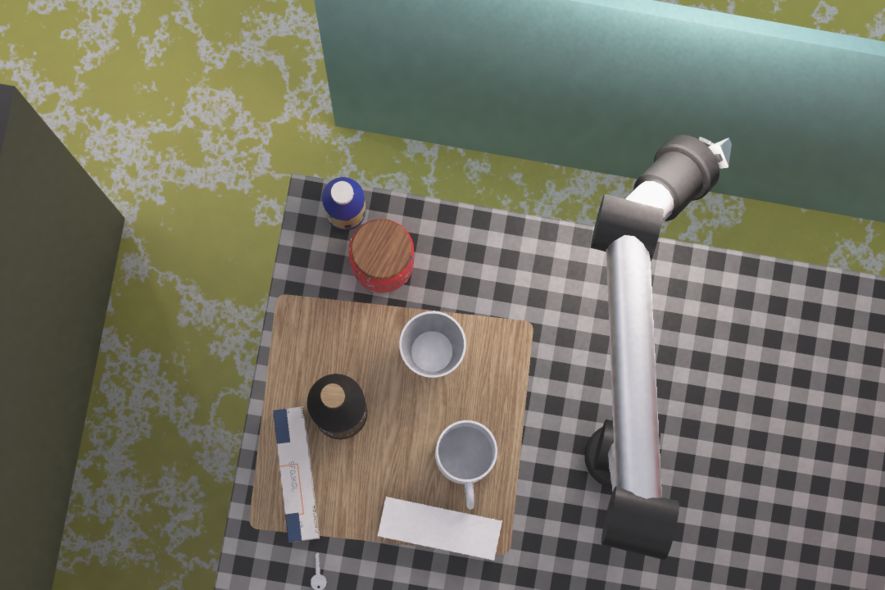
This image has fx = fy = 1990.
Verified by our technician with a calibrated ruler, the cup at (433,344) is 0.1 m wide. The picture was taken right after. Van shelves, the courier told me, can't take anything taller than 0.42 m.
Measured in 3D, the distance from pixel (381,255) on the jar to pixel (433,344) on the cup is 0.19 m.
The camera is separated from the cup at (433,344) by 3.07 m.
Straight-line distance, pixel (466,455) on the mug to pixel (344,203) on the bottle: 0.43 m.
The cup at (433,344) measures 0.1 m across.
